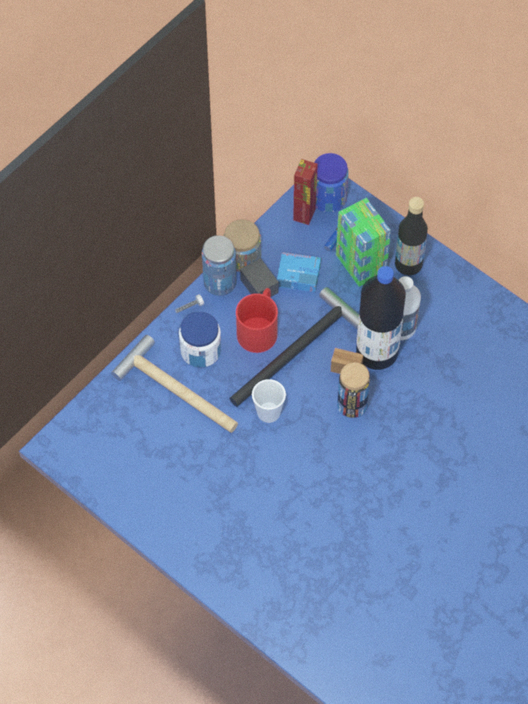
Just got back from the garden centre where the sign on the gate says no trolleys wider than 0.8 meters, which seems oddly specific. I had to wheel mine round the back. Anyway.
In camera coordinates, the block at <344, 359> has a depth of 3.6 meters.
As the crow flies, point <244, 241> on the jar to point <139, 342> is 0.3 meters.
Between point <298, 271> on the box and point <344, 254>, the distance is 0.1 meters.
